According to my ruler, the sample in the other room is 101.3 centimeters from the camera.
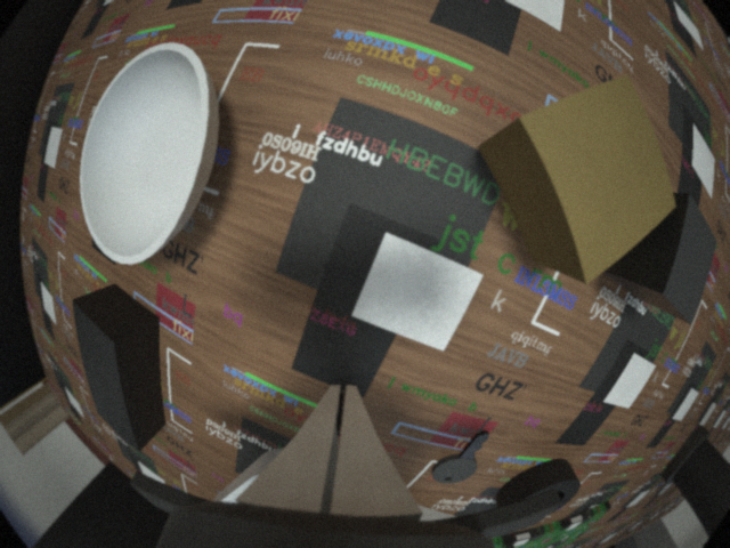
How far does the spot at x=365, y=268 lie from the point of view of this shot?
That's 9.3 centimeters.

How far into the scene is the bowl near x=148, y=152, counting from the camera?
It's roughly 8.5 centimeters from the lens.

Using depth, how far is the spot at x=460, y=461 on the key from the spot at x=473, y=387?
4.7 centimeters

